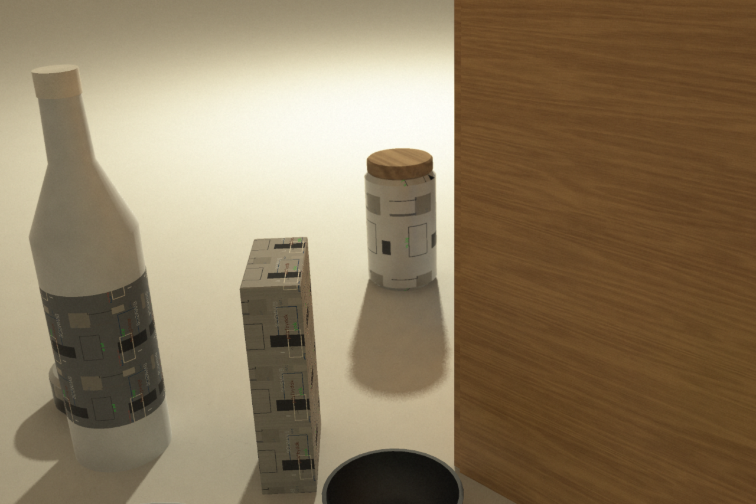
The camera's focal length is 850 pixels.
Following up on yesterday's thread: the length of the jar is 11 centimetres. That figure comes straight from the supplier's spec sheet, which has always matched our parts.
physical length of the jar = 11 centimetres
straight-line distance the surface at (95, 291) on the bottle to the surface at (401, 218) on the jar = 26.7 centimetres
